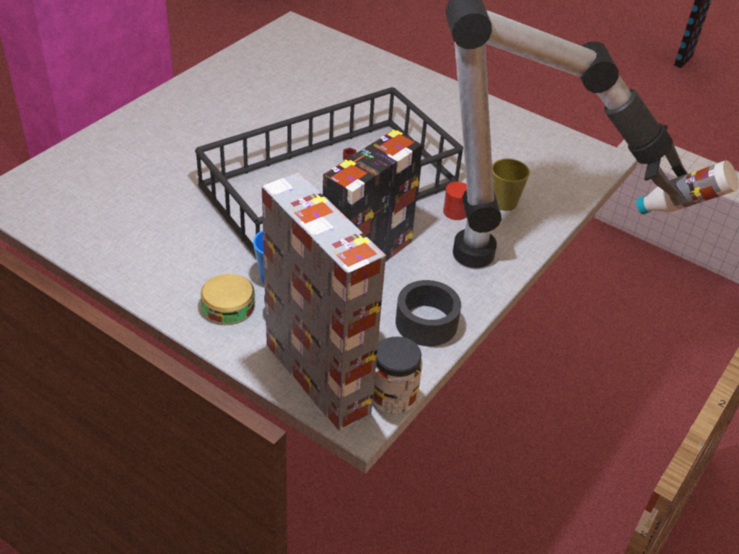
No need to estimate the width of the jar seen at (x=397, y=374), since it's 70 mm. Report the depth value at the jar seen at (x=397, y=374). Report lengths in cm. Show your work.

True span: about 7.0 cm (your figure)
Edge pixels: (375, 372), (420, 377)
Span in pixels = sqrt((420 - 375)^2 + (377 - 372)^2) = 45 px
Focal length: about 930 px
Distance from the camera = focal length * true span / span in pixels = 930 * 7.0 / 45 = 144.7 cm
